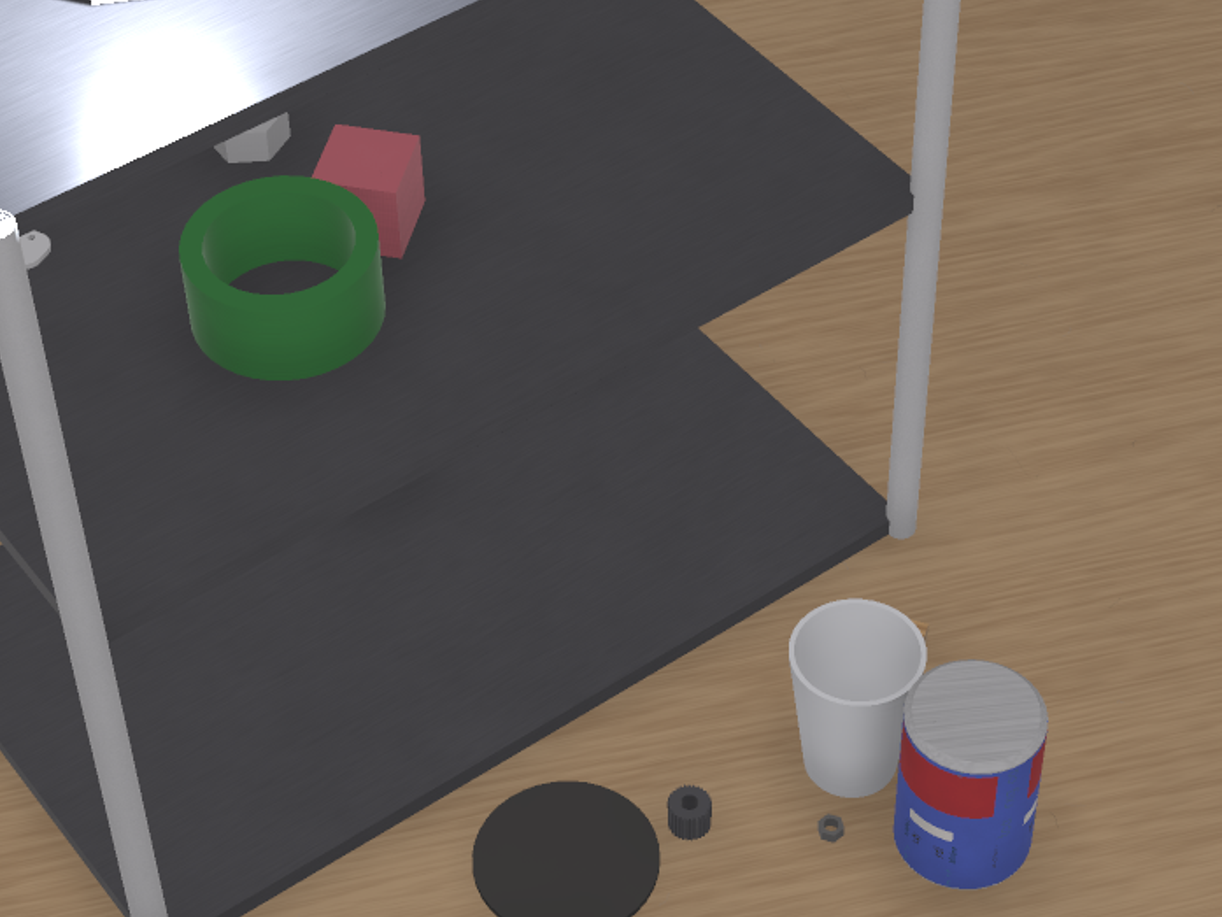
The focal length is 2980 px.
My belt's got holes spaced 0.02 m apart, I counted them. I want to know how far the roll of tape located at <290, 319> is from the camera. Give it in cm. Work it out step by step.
Physical size ~ 9.7 cm
Opposite edges: (184, 289), (381, 267)
Size in pixels = sqrt((381 - 184)**2 + (289 - 267)**2) = 198 px
Depth = focal length * physical size / size in pixels = 2980 * 9.7 / 198 = 146.0 cm
